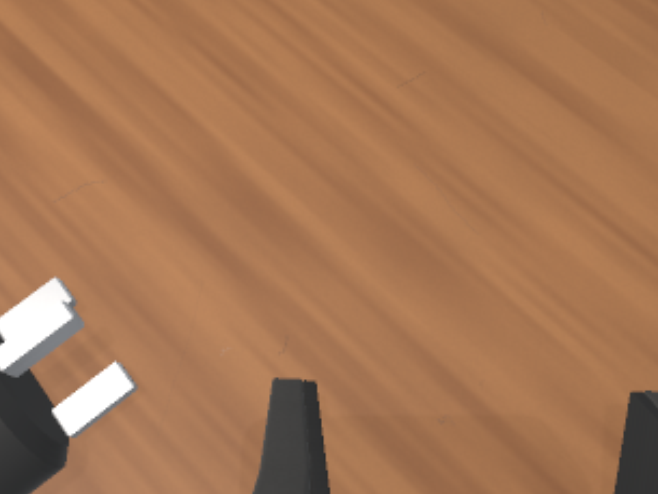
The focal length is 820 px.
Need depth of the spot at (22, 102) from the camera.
186 mm
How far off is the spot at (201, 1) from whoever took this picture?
195 mm
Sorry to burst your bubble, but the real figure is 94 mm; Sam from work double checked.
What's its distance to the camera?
94 mm
